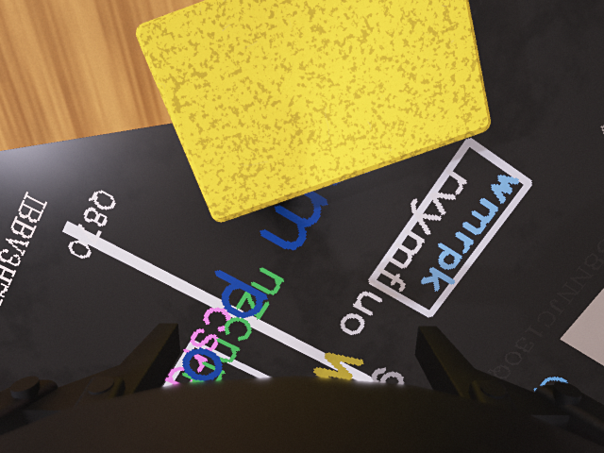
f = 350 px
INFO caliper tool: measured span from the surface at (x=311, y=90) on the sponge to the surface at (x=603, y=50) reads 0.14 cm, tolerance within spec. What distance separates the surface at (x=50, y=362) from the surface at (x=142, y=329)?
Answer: roughly 0.051 m
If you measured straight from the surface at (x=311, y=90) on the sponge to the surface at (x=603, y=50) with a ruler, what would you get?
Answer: About 0.14 m, going by the photo. Is 0.14 cm a typo?
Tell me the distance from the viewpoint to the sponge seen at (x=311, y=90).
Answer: roughly 0.115 m
